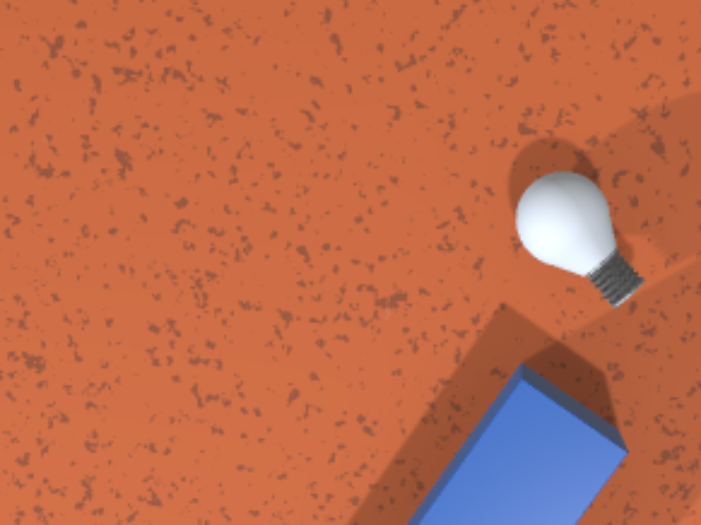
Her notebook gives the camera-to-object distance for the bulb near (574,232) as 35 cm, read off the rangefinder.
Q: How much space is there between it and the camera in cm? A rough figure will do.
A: 35 cm
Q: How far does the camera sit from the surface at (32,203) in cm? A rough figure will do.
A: 40 cm
